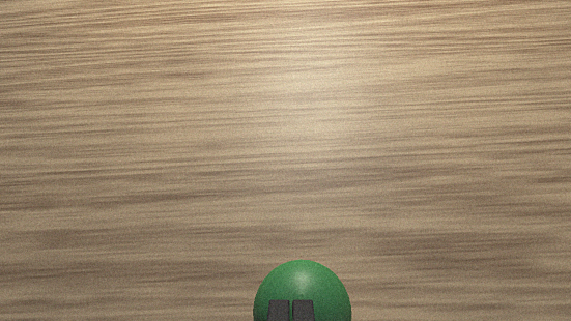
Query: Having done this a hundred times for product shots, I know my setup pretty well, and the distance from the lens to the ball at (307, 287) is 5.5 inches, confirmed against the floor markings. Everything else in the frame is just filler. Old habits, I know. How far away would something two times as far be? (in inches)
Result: 11
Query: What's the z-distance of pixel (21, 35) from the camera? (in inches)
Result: 14
